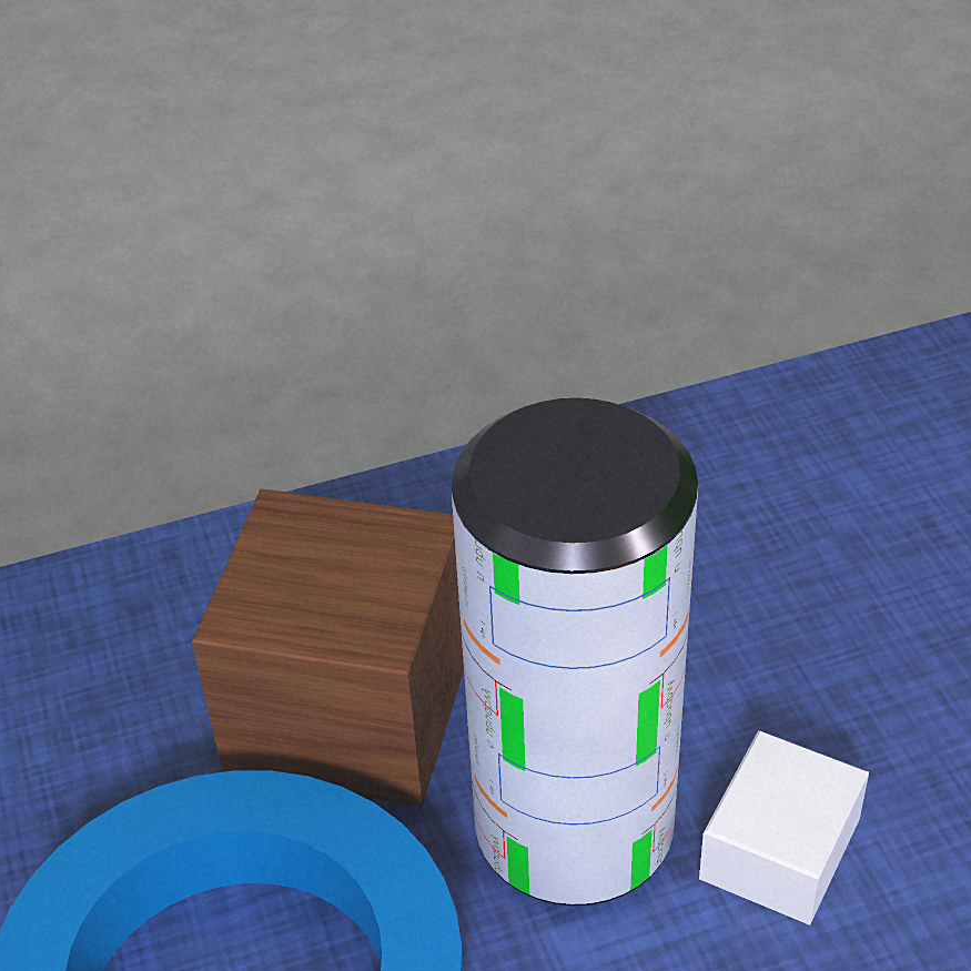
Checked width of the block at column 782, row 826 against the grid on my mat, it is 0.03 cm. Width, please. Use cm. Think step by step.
0.03 cm can't be right, so I'll go by the picture.
Depth ≈ 44.7 cm
Edge pixels: (722, 799), (844, 850)
Apparent size = √((844 − 722)² + (850 − 799)²) = 132 px
Focal length ≈ 1750 px
Real size = depth × apparent size ÷ focal length = 44.7 × 132 ÷ 1750 = 3.4 cm
